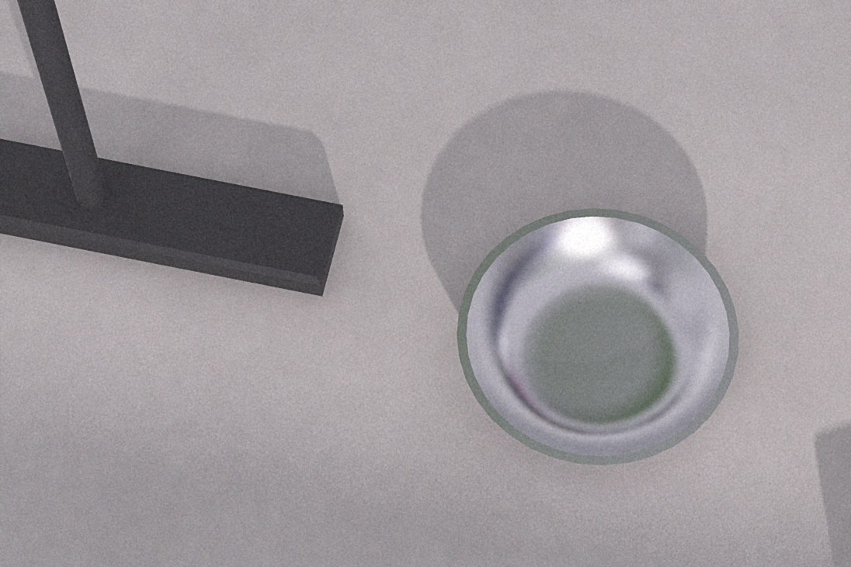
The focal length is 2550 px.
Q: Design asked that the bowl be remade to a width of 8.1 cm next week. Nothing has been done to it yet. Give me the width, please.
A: around 8.9 cm
